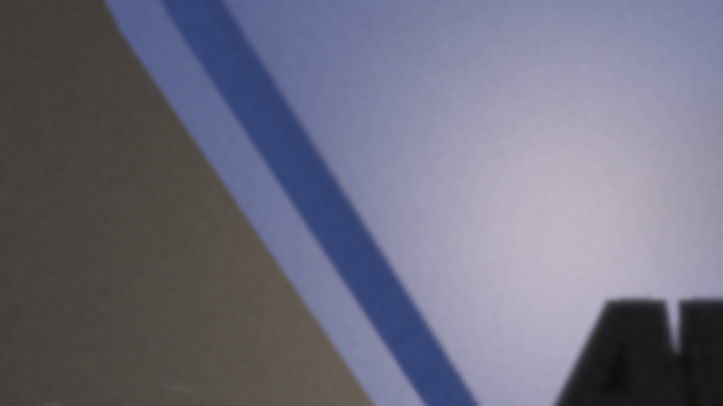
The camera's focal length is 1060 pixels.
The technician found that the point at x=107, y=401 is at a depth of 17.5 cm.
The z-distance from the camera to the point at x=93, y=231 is 15.9 cm.
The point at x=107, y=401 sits 17.5 cm from the camera.
